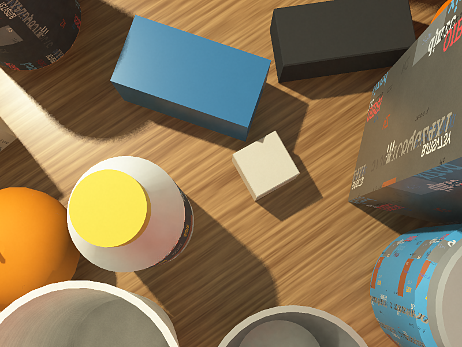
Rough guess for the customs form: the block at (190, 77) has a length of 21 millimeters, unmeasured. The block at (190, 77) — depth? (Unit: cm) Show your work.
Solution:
True size ≈ 7.9 cm
Opposite edges: (120, 54), (259, 101)
Size in the image = √((259 - 120)² + (101 - 54)²) = 147 px
Focal length ≈ 590 px
Depth = focal length · true size / size in the image = 590 · 7.9 / 147 = 31.7 cm
